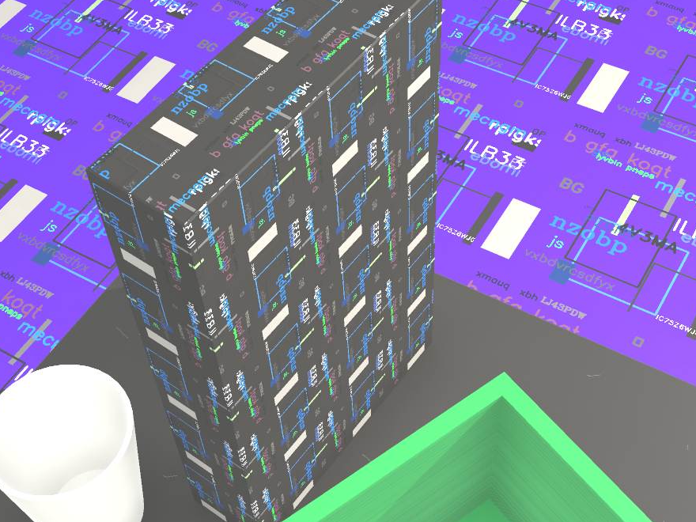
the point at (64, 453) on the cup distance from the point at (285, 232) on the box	25.8 cm
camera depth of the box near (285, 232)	49.6 cm
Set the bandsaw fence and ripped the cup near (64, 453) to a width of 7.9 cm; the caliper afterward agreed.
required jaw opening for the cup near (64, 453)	7.9 cm
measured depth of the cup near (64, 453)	67.4 cm
